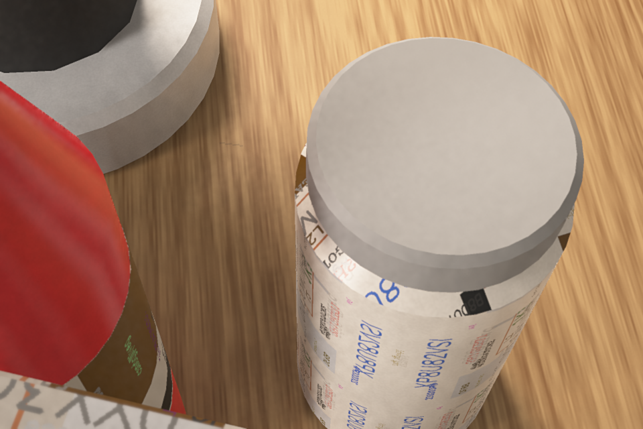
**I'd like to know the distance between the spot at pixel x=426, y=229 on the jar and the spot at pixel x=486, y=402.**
The Euclidean distance from the spot at pixel x=426, y=229 on the jar to the spot at pixel x=486, y=402 measures 140 millimeters.

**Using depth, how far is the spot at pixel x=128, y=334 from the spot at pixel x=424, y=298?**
A string stretched from the spot at pixel x=128, y=334 to the spot at pixel x=424, y=298 would measure 65 millimeters.

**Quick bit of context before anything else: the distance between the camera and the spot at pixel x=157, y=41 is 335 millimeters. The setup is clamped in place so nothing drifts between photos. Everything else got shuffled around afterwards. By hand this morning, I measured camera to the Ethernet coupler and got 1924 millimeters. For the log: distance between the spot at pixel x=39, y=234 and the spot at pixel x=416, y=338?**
A straight line from the spot at pixel x=39, y=234 to the spot at pixel x=416, y=338 would be 88 millimeters long.

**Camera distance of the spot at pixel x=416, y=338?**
The distance from the camera to the spot at pixel x=416, y=338 is 208 millimeters.

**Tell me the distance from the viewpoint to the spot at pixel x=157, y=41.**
Relative to the camera, the spot at pixel x=157, y=41 sits at a depth of 335 millimeters.

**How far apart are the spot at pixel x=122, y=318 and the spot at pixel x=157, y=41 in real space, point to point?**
Going straight from the spot at pixel x=122, y=318 to the spot at pixel x=157, y=41 covers 162 millimeters.

